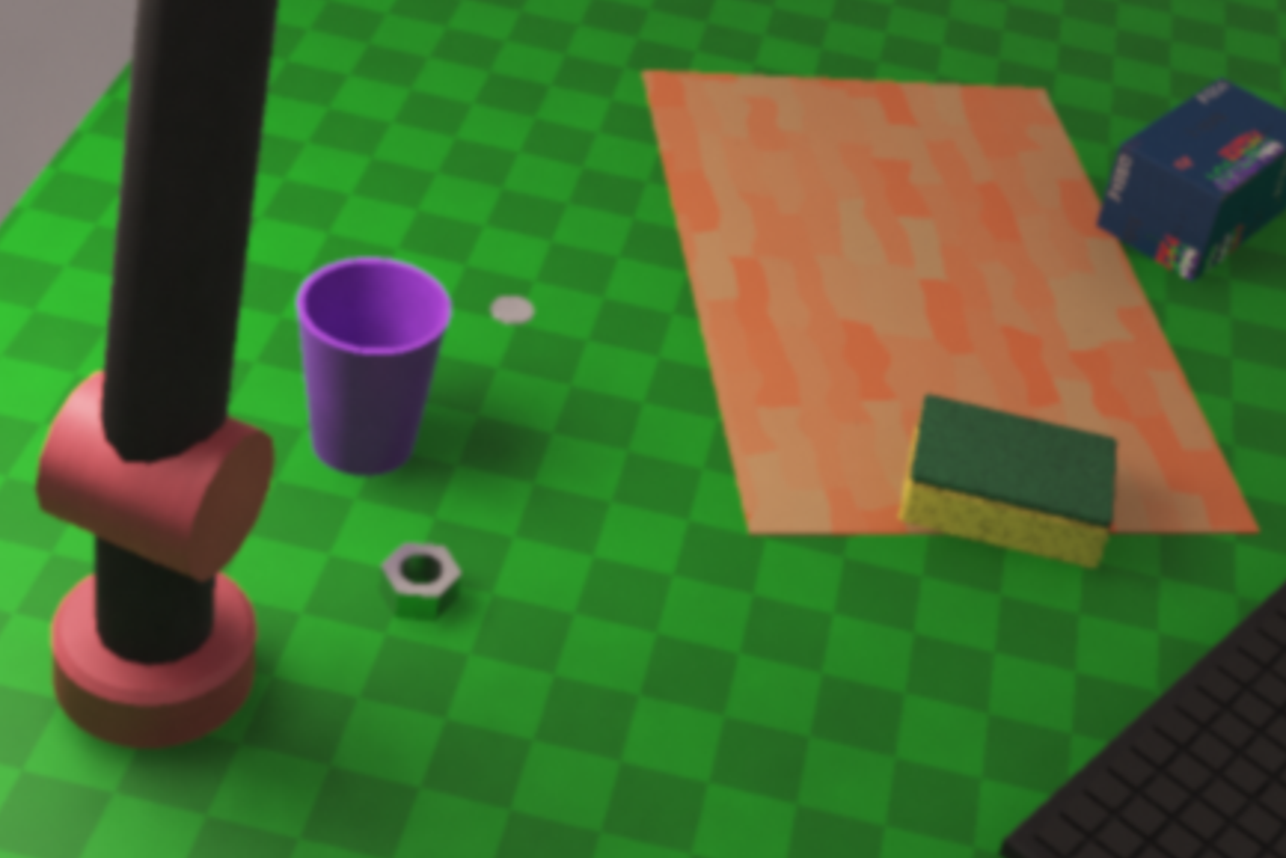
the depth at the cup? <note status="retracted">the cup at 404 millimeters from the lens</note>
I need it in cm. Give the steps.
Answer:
Actual span ≈ 10.5 cm
Opposite edges: (374, 259), (374, 473)
Span in the image = 473 - 259 = 214 px
Focal length ≈ 2240 px
Depth = focal length × actual span / span in the image = 2240 × 10.5 / 214 = 109.9 cm
